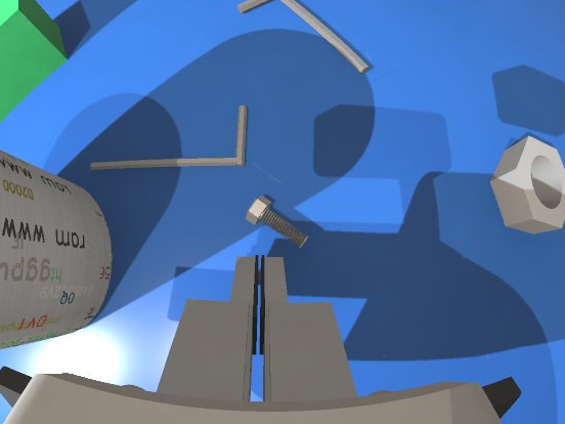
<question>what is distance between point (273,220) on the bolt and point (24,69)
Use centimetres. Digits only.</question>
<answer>17.3</answer>
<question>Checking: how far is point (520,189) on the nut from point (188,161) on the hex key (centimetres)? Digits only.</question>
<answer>14.1</answer>
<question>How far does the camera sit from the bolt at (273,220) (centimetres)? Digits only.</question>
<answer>10.8</answer>
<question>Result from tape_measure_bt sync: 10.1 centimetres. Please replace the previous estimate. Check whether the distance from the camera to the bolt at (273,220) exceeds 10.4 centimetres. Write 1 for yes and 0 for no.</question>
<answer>0</answer>
